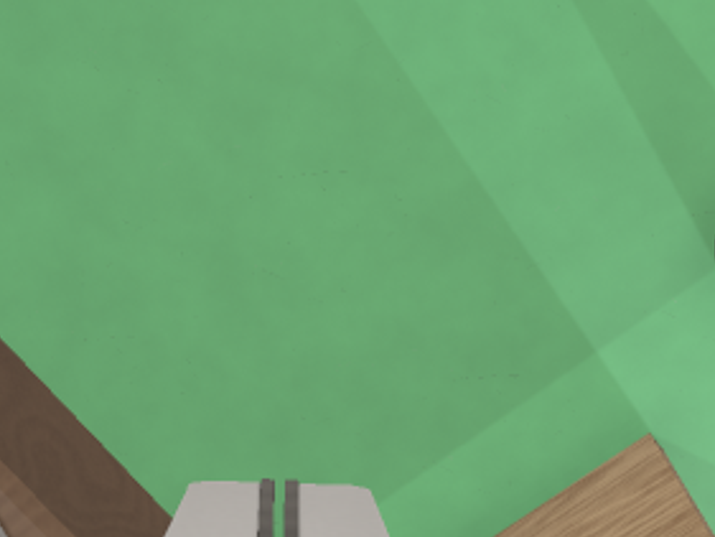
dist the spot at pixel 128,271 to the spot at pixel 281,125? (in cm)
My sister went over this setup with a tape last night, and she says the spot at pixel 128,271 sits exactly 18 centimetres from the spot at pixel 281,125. 18 centimetres.
